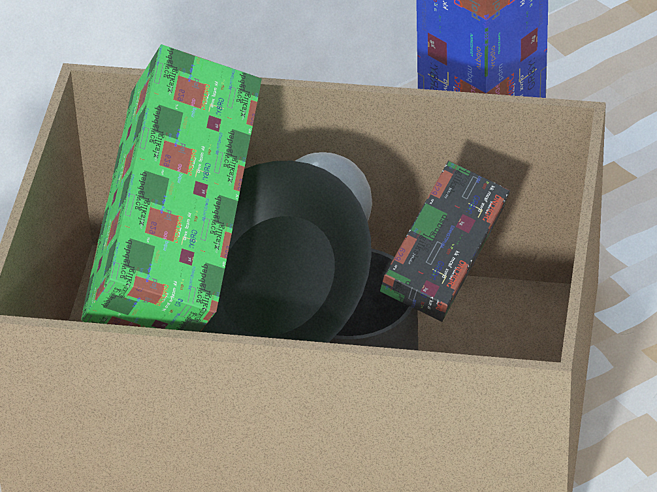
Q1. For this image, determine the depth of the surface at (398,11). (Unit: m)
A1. 2.7 m

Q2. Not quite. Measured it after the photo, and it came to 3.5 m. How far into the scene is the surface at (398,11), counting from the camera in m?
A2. 3.5 m

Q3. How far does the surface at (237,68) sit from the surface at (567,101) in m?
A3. 0.93 m

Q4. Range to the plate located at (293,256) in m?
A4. 2.44 m

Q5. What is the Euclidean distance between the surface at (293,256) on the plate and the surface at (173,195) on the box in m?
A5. 0.14 m

